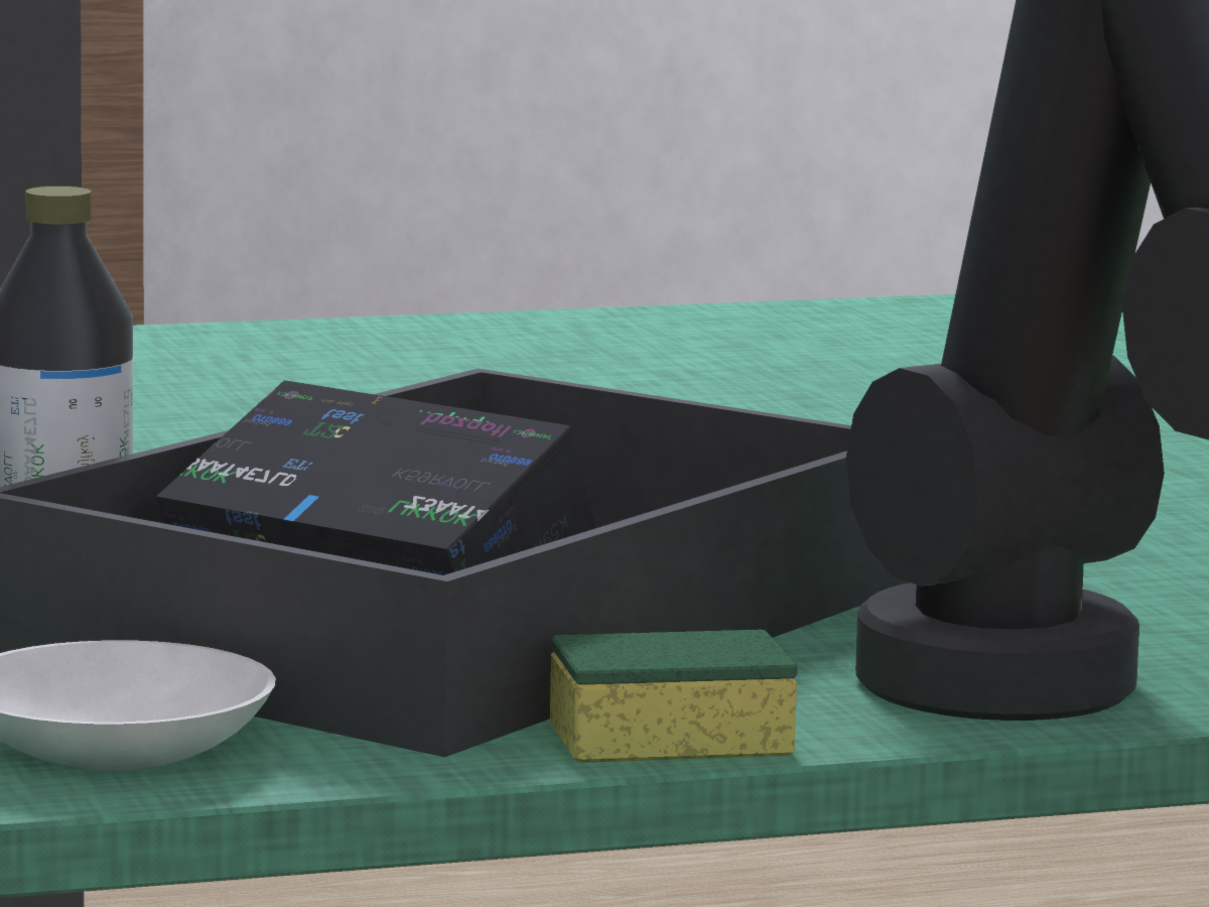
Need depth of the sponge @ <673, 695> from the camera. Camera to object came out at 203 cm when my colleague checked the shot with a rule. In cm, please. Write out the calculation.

Depth ≈ 203.0 cm (from the question)
Answer: 203.0 cm
